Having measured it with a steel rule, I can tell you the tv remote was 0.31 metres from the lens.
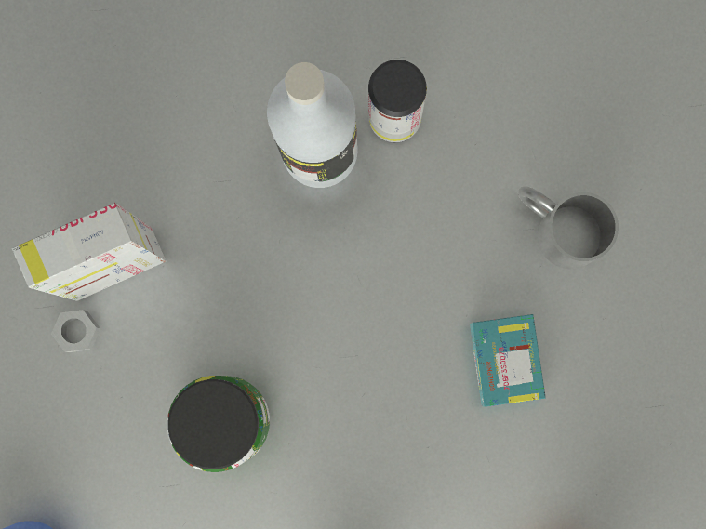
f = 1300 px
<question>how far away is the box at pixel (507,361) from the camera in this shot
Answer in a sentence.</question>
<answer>The range from the camera to the box at pixel (507,361) is 1.248 metres.</answer>
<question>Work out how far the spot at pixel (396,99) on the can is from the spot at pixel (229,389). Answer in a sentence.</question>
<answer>Measured in 3D, the distance from the spot at pixel (396,99) on the can to the spot at pixel (229,389) is 0.302 metres.</answer>
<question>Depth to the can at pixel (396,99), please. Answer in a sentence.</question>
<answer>The camera sees the can at pixel (396,99) at a depth of 1.171 metres.</answer>
